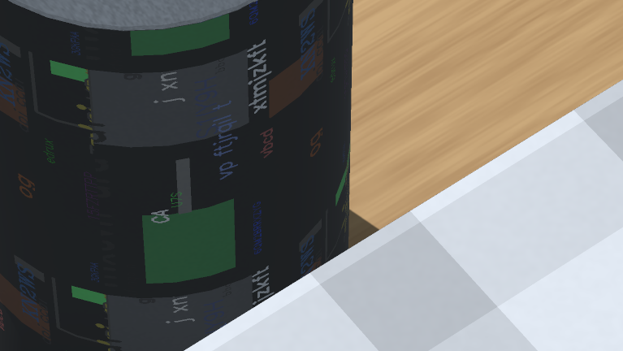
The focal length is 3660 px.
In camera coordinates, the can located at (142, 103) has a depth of 21.7 inches.
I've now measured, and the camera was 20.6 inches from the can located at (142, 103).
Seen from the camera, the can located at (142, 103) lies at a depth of 20.6 inches.
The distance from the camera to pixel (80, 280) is 22.2 inches.
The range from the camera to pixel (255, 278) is 22.4 inches.
